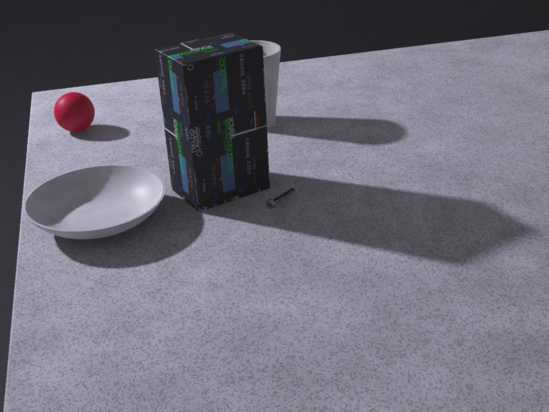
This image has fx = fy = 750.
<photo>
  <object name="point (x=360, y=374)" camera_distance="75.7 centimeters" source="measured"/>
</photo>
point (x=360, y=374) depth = 75.7 centimeters
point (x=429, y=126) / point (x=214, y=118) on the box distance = 44.8 centimeters
